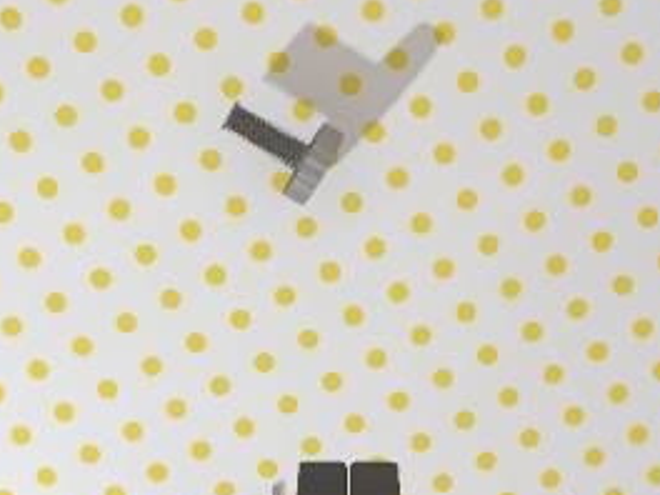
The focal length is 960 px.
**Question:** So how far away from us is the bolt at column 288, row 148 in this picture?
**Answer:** 0.439 meters

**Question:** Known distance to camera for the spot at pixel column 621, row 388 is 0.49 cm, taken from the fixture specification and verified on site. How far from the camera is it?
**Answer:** About 0.495 meters, going by the photo. Is 0.49 cm a typo?

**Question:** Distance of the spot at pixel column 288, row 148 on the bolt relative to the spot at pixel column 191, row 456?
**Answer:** 0.167 meters

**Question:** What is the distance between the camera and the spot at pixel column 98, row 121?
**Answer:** 0.458 meters

